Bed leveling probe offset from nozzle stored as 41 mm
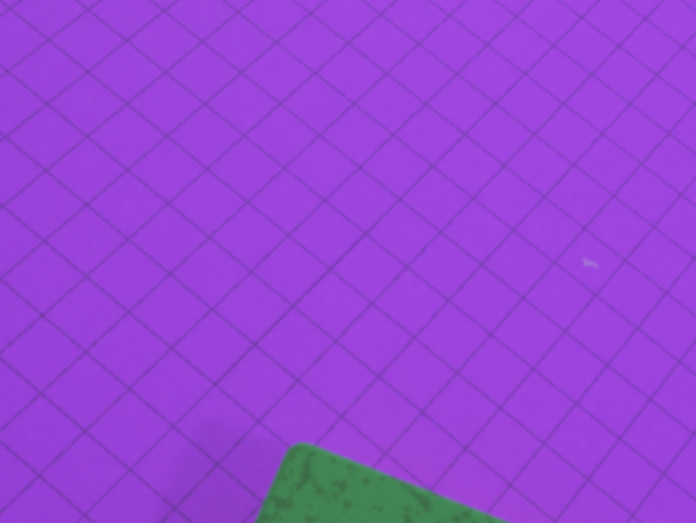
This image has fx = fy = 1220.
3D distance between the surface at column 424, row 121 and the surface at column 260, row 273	44 mm
